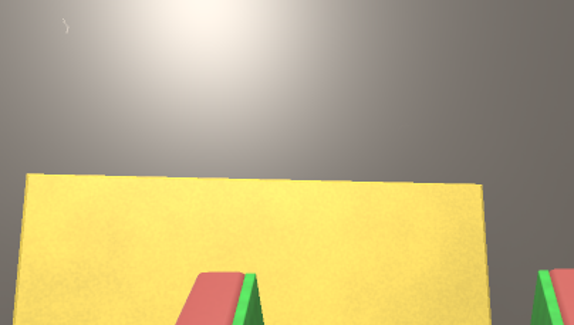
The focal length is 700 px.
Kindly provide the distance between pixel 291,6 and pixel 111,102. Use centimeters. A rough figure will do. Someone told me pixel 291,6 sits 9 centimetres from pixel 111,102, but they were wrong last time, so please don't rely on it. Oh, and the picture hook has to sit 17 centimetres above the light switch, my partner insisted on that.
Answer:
approx. 7 centimetres
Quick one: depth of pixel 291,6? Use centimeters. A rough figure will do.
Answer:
approx. 25 centimetres
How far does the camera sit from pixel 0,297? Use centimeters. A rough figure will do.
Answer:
approx. 22 centimetres
